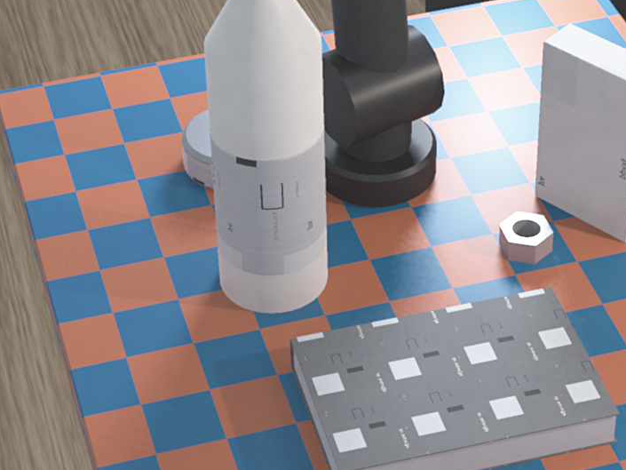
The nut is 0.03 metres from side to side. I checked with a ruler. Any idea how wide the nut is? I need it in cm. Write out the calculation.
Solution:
Actual span = 3.0 cm (as stated)
So the width is 3.0 cm.
